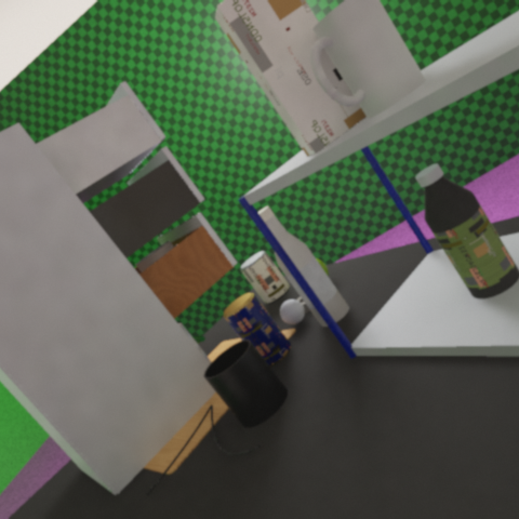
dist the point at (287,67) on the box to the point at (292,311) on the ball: 0.524 m
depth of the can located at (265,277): 1.222 m
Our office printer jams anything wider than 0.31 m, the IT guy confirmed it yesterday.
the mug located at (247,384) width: 0.082 m
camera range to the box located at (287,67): 0.564 m
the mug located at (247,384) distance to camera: 0.742 m
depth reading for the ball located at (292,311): 0.988 m
